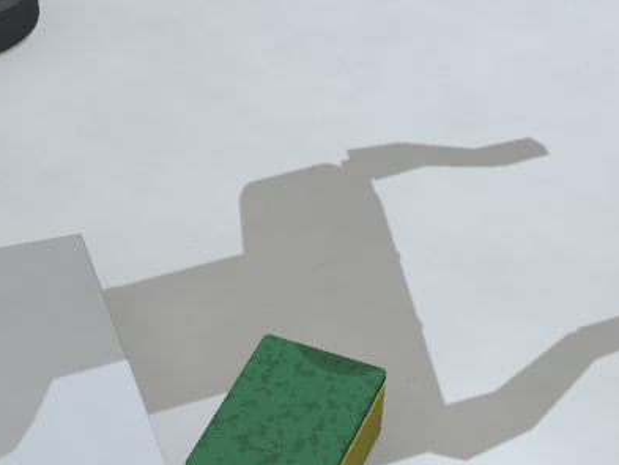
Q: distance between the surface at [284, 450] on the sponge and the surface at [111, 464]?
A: Roughly 75 mm in a straight line.
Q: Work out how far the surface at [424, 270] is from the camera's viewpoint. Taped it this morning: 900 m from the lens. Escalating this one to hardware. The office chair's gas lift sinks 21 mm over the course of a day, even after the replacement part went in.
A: That 900 m doesn't fit this picture. I'd estimate 896 mm.
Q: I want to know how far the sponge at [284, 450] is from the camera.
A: I'd say 738 mm.
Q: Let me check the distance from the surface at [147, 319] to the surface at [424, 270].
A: roughly 146 mm
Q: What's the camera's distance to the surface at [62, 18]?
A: The depth is 1068 mm.
